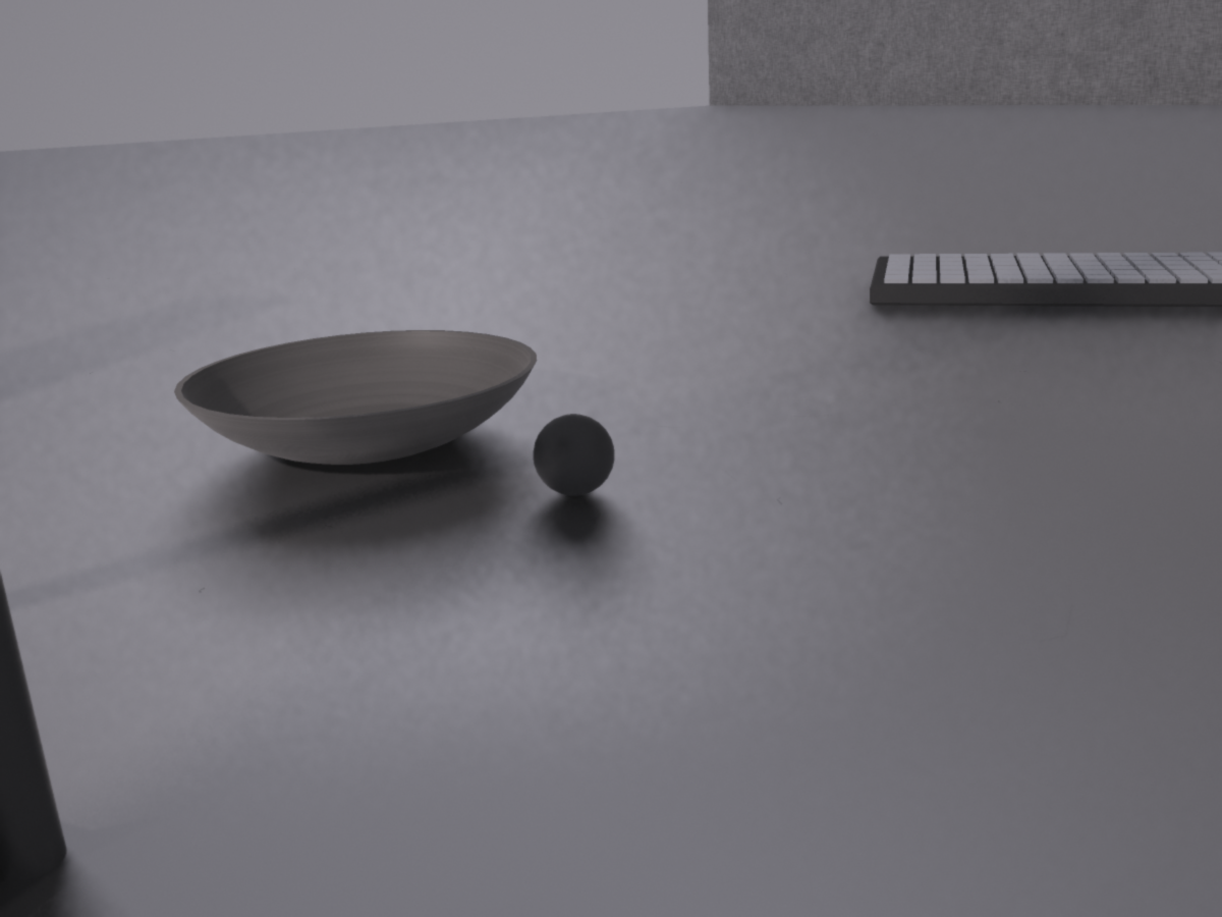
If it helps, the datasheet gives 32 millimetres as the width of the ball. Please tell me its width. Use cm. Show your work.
Actual span = 3.2 cm (given)
No estimate is needed, so the answer is 3.2 cm.
